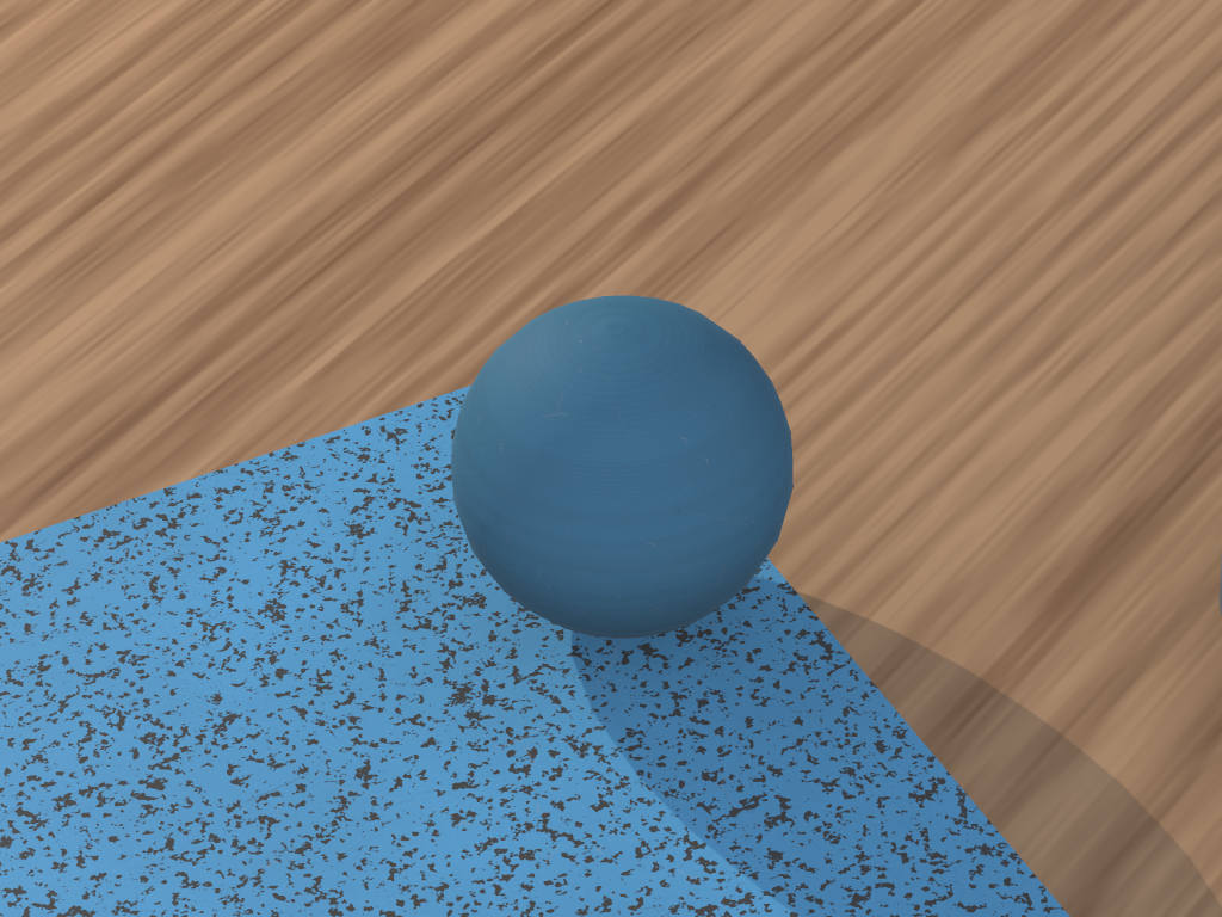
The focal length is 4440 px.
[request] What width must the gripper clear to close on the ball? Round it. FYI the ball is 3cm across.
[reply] 3cm wide.
